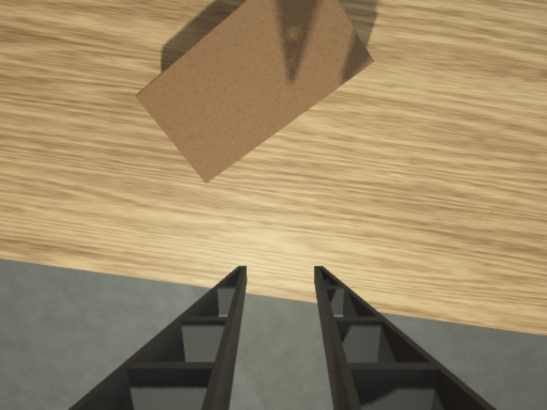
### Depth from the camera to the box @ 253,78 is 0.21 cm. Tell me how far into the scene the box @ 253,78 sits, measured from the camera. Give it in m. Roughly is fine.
I think there's been a mix-up: it looks like 0.21m, not 0.21 cm.

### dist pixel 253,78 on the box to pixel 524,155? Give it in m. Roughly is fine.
Approximately 0.22m

